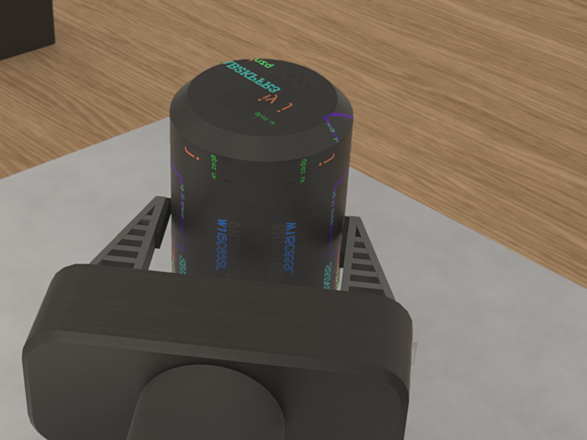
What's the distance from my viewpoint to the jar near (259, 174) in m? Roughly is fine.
Roughly 0.43 m
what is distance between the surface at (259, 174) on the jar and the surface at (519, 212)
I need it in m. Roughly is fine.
Roughly 2.05 m
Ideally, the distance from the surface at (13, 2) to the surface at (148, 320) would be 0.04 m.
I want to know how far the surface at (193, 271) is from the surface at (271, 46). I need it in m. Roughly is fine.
Roughly 2.62 m
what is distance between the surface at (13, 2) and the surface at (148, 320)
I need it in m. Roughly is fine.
Roughly 2.62 m
